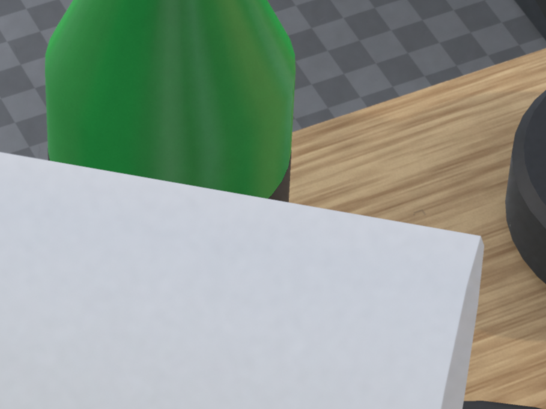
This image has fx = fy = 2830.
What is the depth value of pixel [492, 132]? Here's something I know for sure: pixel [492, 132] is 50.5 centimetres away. You said it's 50.5 centimetres.
